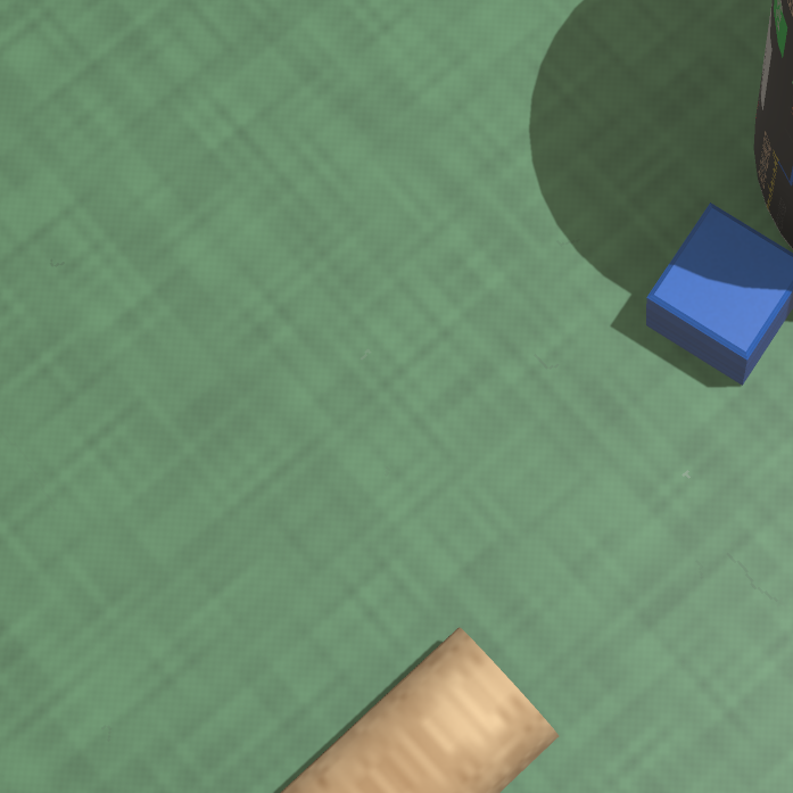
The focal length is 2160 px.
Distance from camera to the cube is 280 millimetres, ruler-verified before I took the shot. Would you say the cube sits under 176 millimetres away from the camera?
No
